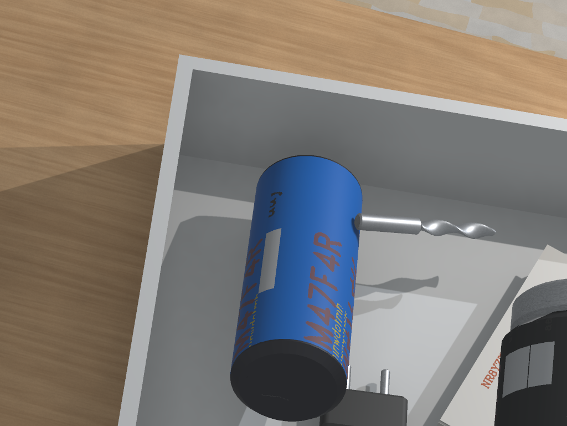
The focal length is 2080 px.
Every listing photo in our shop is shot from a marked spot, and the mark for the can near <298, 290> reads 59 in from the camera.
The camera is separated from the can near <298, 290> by 59 in.
